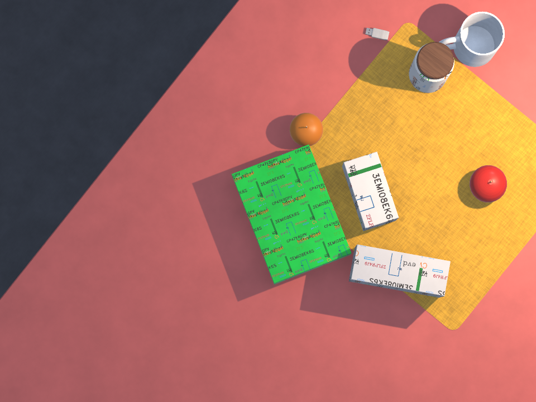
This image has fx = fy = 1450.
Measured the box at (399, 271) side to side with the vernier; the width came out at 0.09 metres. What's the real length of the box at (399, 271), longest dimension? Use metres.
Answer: 0.23
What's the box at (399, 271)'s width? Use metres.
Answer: 0.09
